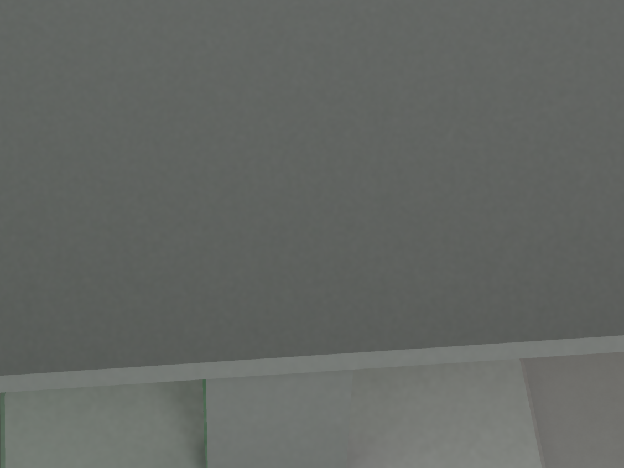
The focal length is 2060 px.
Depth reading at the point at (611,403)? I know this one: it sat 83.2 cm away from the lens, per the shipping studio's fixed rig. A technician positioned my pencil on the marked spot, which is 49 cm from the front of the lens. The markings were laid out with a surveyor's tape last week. 83.2 cm
